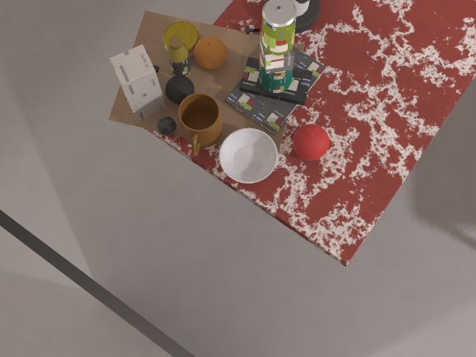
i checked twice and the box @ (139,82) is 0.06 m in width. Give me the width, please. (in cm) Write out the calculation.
Real size = 6.0 cm (from the question)
There's nothing to calculate: the width is 6.0 cm.
